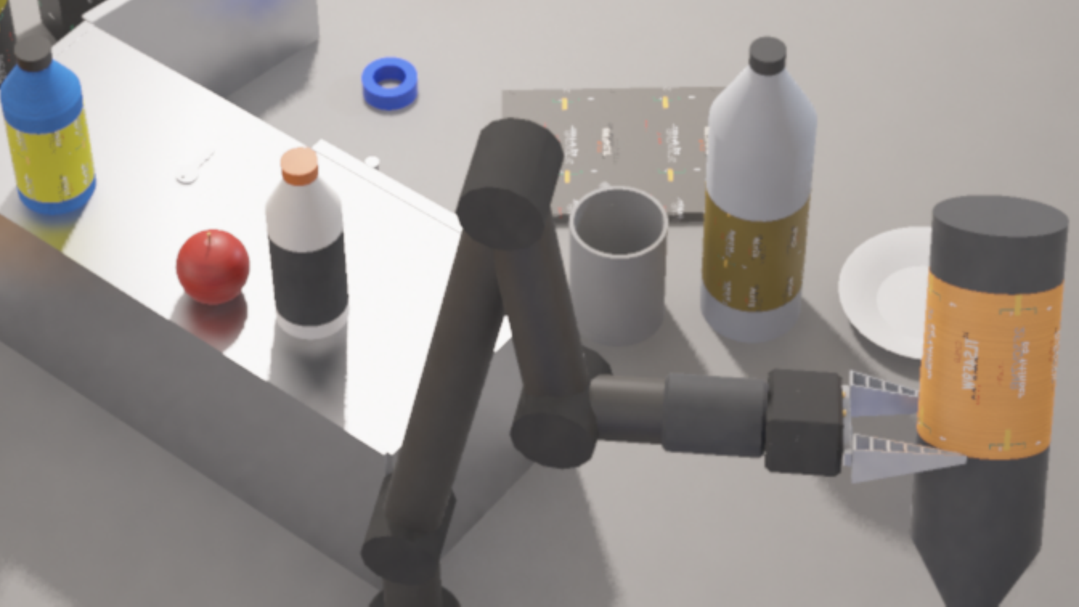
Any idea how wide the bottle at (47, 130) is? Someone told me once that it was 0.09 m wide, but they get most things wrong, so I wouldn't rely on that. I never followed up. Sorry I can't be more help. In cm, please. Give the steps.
Depth ≈ 232.3 cm
Endpoints: (7, 132), (86, 117)
Size in pixels = √((86 - 7)² + (132 - 117)²) = 80 px
Focal length ≈ 2850 px
Actual size = depth · size in pixels / focal length = 232.3 · 80 / 2850 = 6.5 cm
